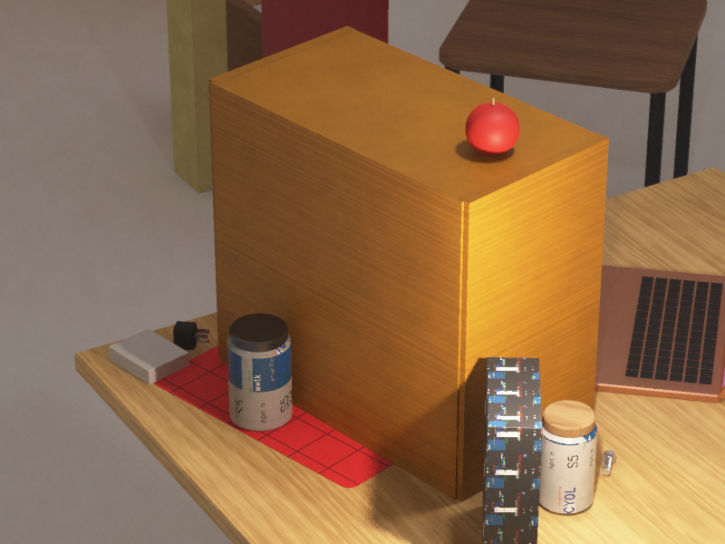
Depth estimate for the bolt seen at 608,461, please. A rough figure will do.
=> 291 centimetres
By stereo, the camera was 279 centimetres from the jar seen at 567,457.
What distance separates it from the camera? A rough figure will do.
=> 279 centimetres
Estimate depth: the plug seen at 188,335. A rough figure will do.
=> 315 centimetres
